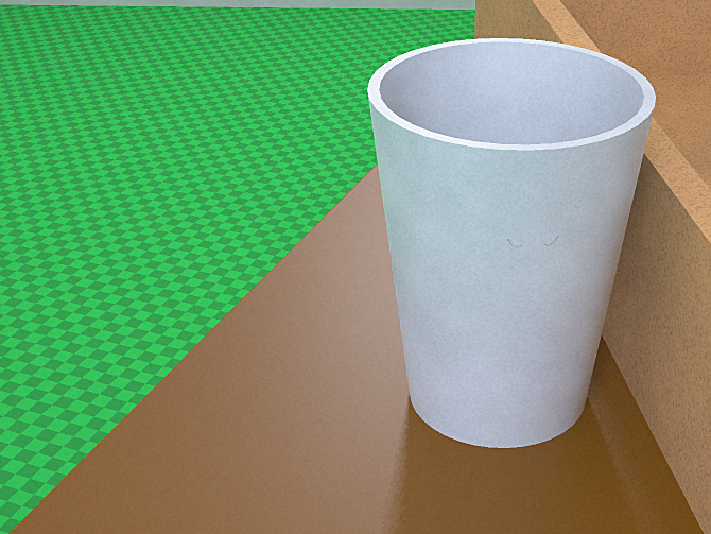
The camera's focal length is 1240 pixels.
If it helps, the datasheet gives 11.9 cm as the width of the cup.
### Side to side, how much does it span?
11.9 cm

